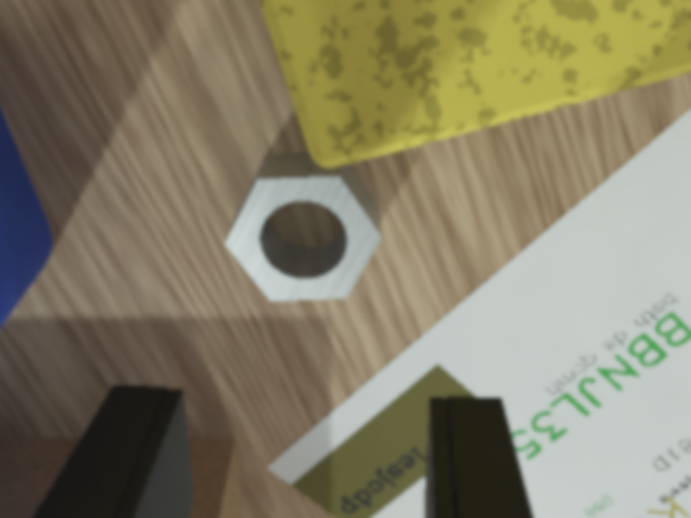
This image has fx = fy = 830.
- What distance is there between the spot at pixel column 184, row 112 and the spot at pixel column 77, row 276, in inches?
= 1.7
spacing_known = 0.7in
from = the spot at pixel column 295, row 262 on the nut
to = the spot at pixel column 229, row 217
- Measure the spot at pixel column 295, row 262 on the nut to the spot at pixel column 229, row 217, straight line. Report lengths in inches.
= 0.7
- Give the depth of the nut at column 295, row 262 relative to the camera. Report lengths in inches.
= 6.8
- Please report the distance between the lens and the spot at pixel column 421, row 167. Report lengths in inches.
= 6.7
